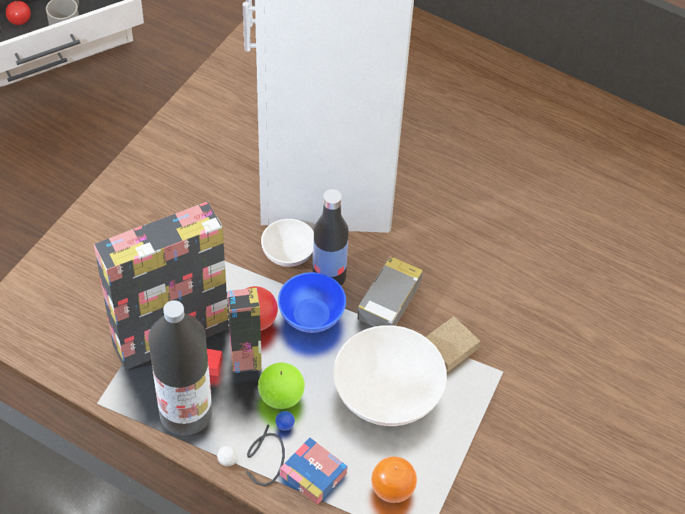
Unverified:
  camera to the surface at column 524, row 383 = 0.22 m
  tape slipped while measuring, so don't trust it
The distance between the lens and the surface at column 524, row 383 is 2.39 m.
